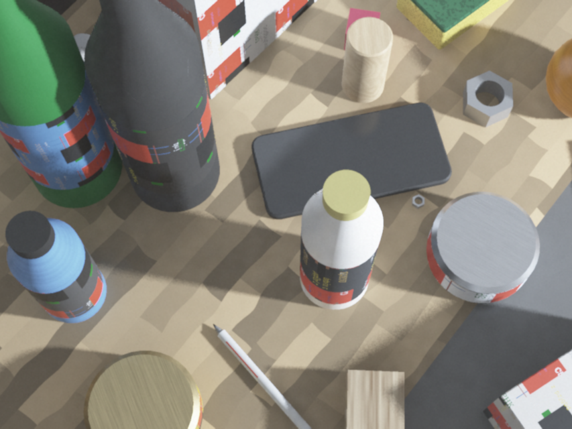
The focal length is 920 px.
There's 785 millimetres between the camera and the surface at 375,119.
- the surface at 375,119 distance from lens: 785 millimetres
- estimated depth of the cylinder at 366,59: 731 millimetres
